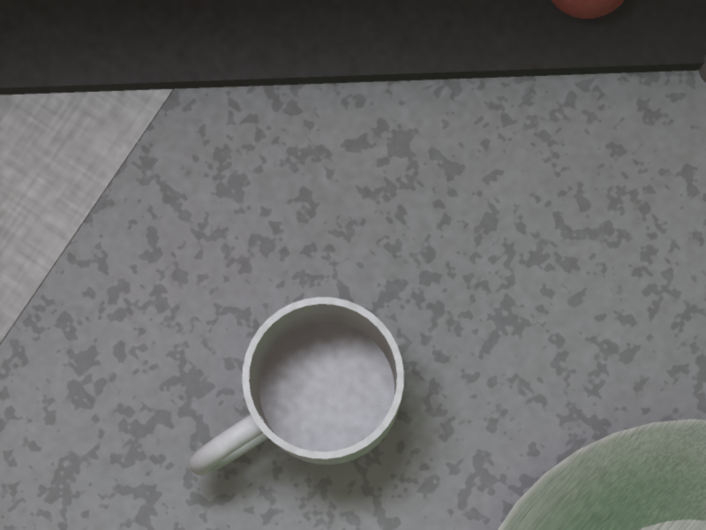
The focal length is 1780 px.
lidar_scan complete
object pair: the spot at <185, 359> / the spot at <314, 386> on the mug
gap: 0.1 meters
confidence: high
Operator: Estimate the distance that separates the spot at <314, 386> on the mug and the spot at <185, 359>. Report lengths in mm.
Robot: 100 millimetres
